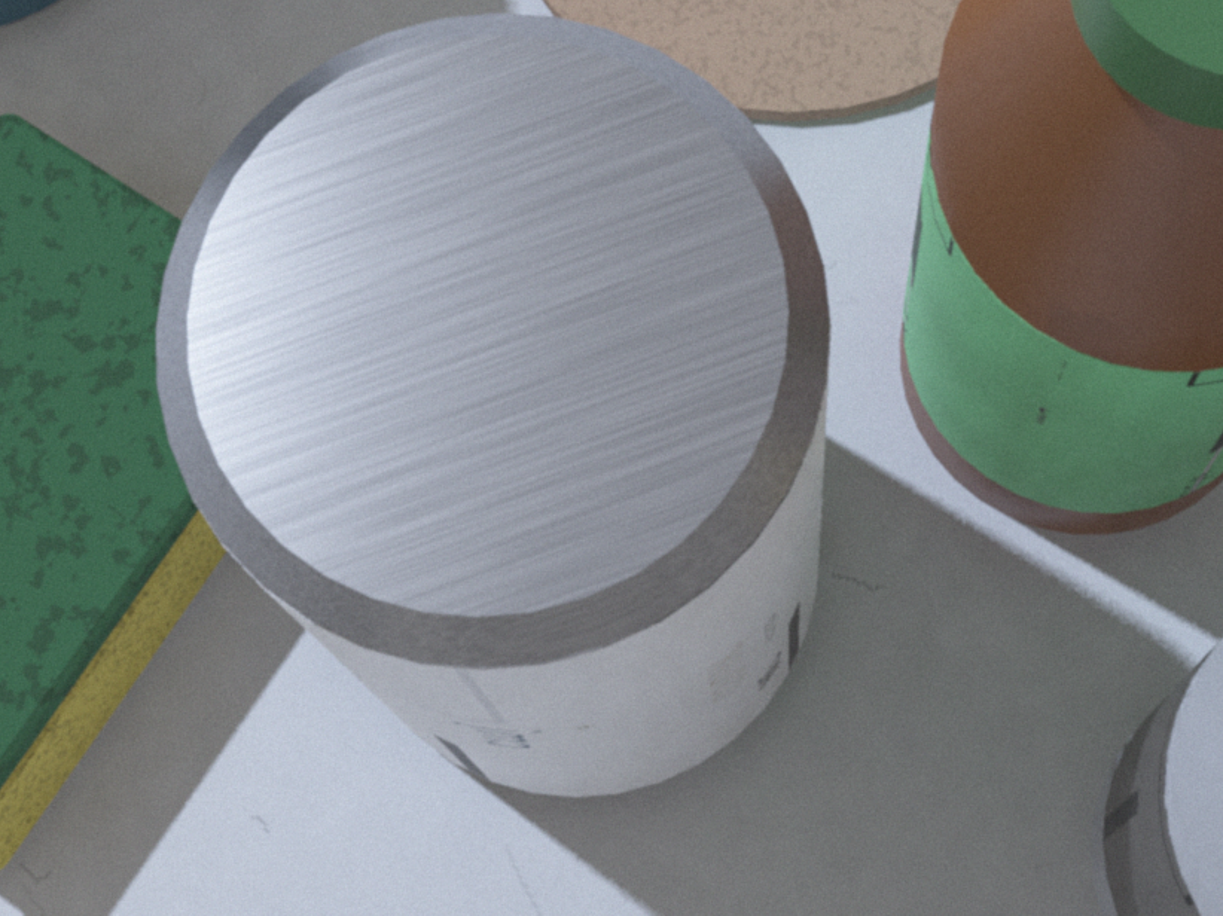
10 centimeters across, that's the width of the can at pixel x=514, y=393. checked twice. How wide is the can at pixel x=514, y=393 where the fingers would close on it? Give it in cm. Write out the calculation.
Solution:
True size = 10.0 cm (your figure)
No estimate is needed, so the answer is 10.0 cm.
